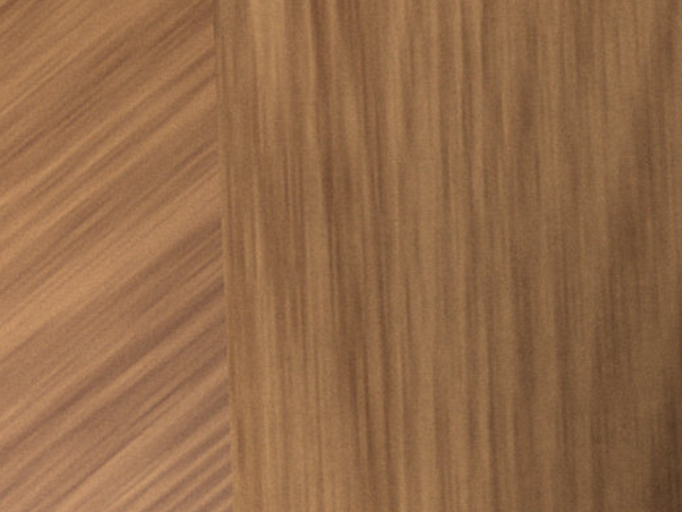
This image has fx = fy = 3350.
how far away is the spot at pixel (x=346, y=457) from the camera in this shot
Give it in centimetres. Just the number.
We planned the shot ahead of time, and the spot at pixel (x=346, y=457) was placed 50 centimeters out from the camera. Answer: 50
